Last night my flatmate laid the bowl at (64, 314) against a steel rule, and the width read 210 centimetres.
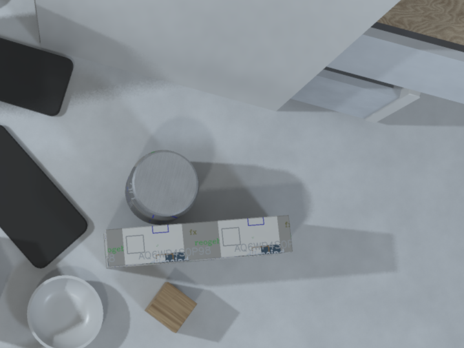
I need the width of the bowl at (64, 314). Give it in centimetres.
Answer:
It looks closer to 8 centimetres, so I'd double-check that 210 centimetres.
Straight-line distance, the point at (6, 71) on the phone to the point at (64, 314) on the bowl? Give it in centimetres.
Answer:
28 centimetres
